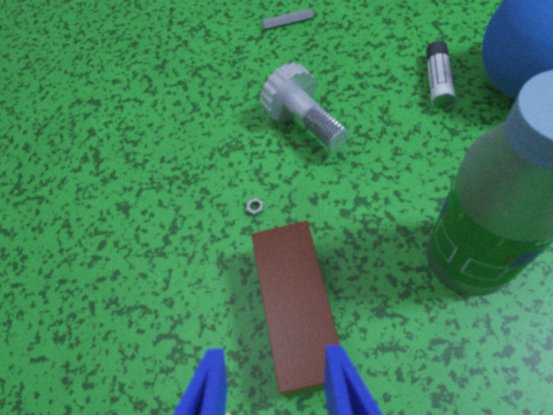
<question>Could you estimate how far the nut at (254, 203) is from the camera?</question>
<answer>0.257 meters</answer>
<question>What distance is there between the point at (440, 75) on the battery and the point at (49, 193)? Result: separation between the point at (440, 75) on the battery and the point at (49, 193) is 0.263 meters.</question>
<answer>0.263 meters</answer>
